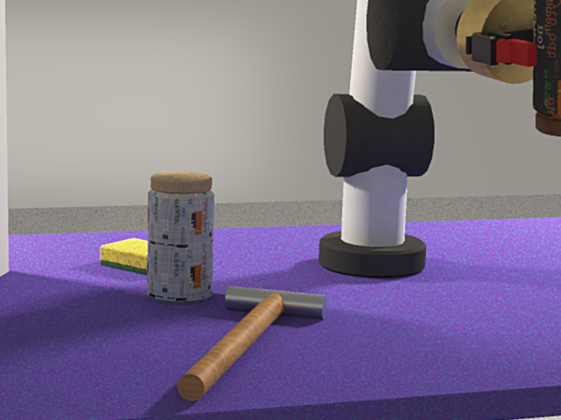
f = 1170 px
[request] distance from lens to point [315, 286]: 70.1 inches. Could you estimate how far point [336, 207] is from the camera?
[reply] 306 inches
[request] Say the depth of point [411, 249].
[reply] 73.1 inches
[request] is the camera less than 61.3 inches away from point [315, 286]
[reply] nope
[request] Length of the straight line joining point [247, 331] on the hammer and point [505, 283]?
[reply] 22 inches
